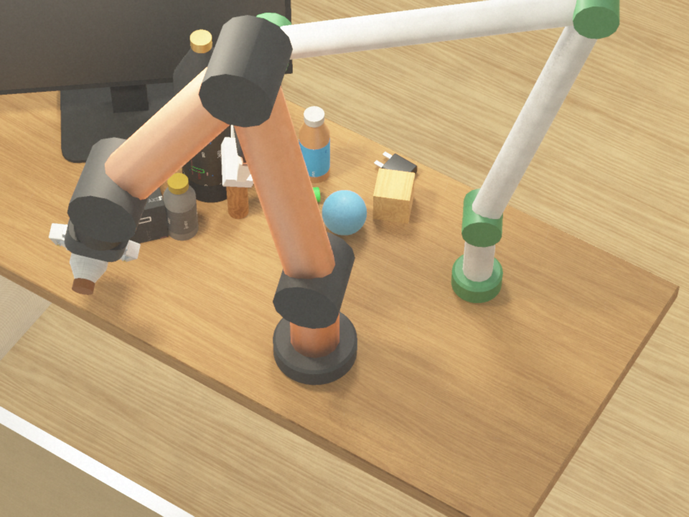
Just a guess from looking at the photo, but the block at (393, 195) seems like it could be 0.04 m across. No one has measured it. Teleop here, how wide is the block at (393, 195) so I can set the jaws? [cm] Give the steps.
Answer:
Distance ~ 285.7 cm
Edge pixels: (374, 193), (412, 198)
Size in the image = sqrt((412 - 374)**2 + (198 - 193)**2) = 38 px
Focal length ~ 1930 px
Physical size = distance * size in the image / focal length = 285.7 * 38 / 1930 = 5.6 cm
